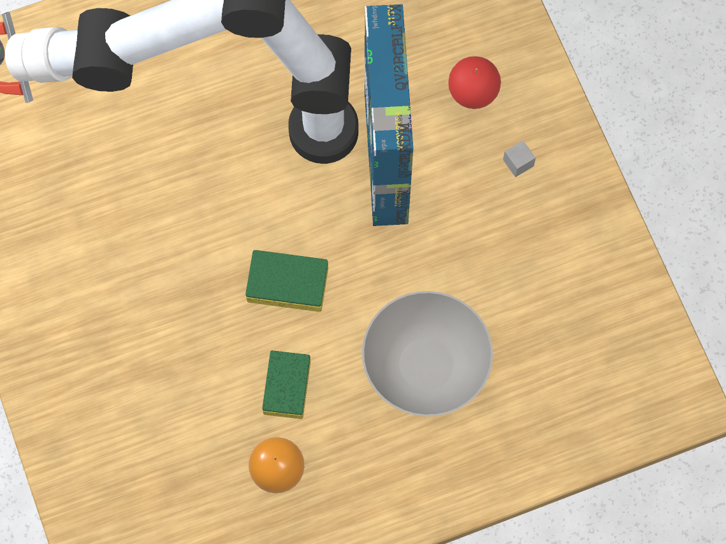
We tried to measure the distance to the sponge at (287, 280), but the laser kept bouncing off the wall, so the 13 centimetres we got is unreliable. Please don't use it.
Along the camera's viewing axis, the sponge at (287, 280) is 262 centimetres out.
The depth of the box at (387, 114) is 243 centimetres.
